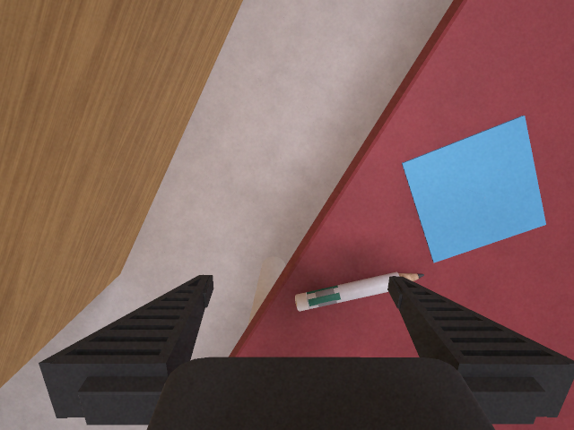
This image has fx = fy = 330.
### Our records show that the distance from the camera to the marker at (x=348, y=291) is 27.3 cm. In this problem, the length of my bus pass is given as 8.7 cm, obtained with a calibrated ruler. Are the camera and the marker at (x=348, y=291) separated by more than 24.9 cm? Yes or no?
Yes.

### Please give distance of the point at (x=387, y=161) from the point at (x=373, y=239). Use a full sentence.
The distance from the point at (x=387, y=161) to the point at (x=373, y=239) is 6.4 cm.

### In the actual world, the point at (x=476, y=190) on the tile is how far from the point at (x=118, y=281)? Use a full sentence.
Taking depth into account, the point at (x=476, y=190) on the tile and the point at (x=118, y=281) are 131.5 cm apart.

